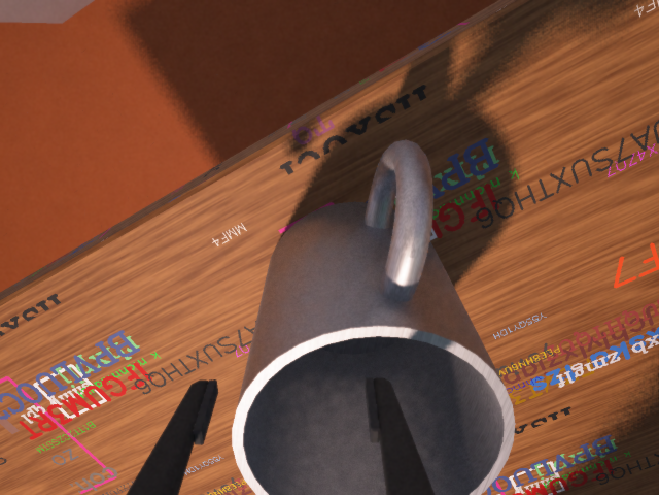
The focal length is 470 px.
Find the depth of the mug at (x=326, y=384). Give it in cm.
Approx. 20.5 cm.

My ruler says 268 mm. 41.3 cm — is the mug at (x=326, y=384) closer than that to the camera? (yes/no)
Yes.

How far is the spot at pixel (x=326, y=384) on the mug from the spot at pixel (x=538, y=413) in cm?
Approx. 16.2 cm.

